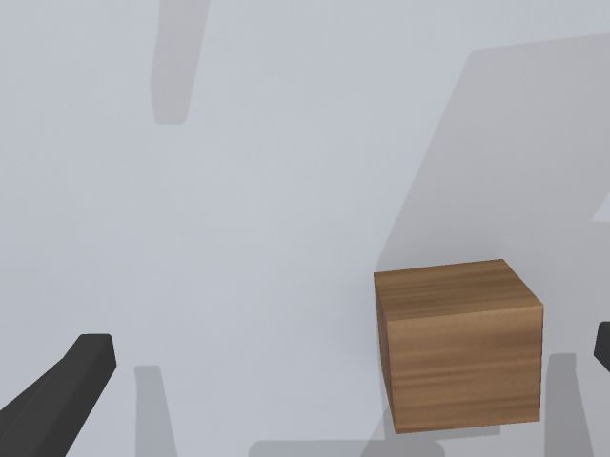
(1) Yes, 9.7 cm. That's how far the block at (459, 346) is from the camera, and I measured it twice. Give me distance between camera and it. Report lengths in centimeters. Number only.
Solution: 9.7
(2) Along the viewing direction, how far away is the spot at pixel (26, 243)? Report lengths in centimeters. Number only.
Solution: 11.5
